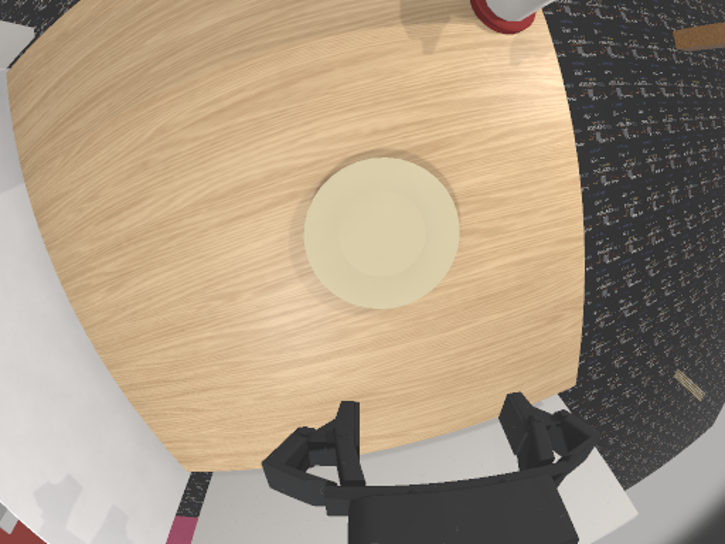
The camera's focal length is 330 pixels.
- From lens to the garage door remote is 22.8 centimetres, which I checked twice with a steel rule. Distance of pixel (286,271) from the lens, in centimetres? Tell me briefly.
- Approximately 43 centimetres.
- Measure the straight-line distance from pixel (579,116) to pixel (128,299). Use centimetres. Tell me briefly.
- I get 179.2 centimetres.
